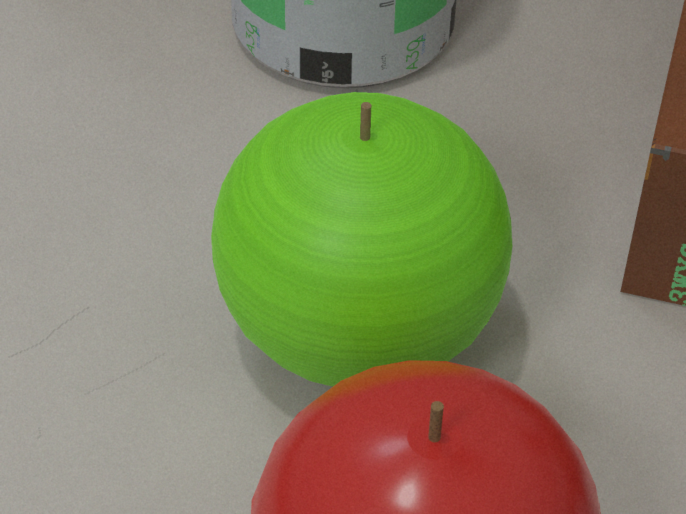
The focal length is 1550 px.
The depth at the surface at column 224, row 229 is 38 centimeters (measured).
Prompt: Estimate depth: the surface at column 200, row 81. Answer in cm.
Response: 49.5

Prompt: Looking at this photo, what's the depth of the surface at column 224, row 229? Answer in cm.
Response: 38

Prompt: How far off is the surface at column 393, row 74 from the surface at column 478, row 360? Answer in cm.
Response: 11.4

